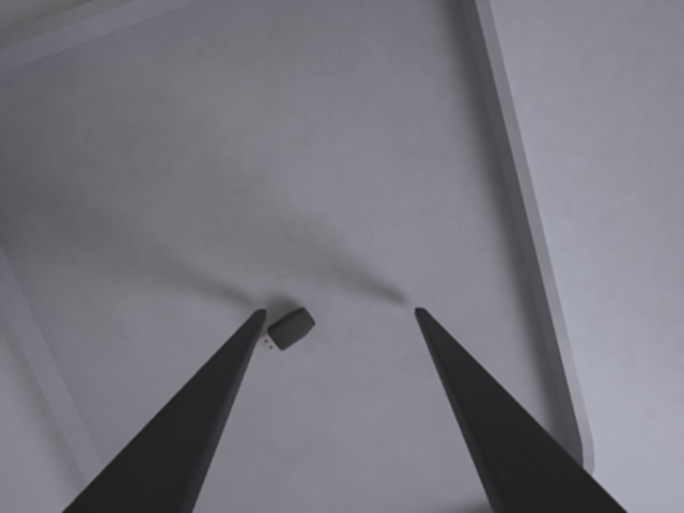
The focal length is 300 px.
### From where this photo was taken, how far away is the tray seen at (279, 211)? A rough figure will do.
13 cm.

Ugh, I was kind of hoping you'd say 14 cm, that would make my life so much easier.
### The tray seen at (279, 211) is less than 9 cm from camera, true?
No.

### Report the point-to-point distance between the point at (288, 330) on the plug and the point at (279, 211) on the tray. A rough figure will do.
5 cm.

